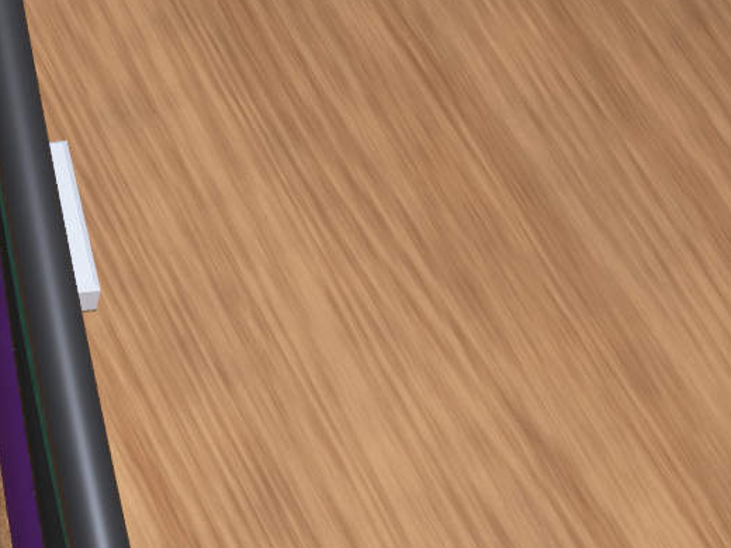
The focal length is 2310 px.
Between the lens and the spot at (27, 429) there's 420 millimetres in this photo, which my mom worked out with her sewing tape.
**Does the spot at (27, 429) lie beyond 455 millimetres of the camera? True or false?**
False

